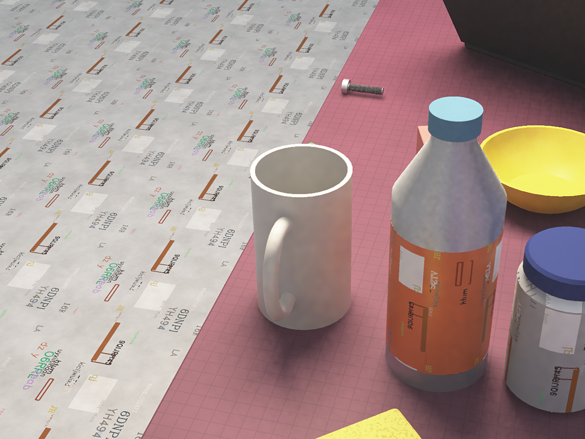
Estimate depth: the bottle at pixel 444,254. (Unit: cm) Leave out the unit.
53.4

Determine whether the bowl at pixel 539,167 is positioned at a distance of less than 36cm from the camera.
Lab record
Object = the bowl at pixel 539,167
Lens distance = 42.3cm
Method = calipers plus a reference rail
nope

